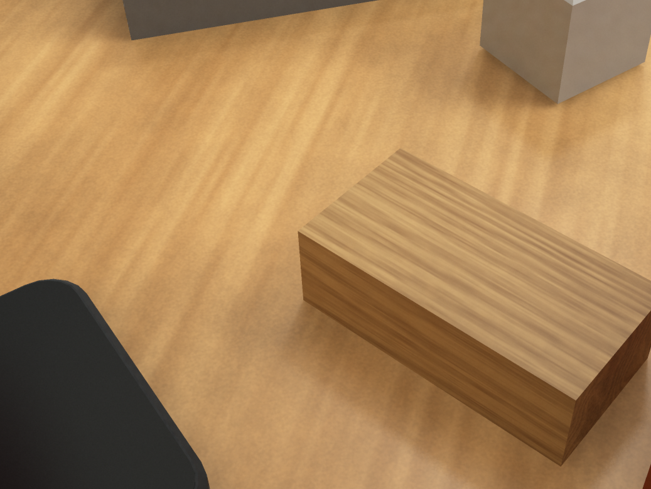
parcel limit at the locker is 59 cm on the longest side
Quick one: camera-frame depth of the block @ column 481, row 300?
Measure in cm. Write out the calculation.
Real size ≈ 7.1 cm
Edges: (337, 199), (625, 385)
Size in the image = √((625 - 337)² + (385 - 199)²) = 343 px
Focal length ≈ 1030 px
Distance = focal length · real size / size in the image = 1030 · 7.1 / 343 = 21.3 cm
